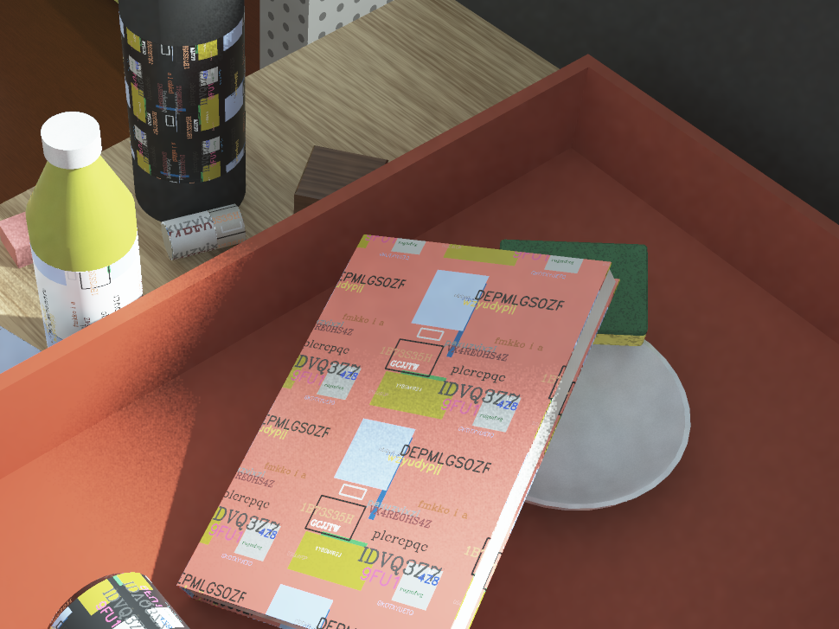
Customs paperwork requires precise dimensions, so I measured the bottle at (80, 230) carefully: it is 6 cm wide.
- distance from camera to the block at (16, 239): 95 cm.
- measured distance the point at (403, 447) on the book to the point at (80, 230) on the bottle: 21 cm.
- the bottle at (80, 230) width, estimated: 6 cm.
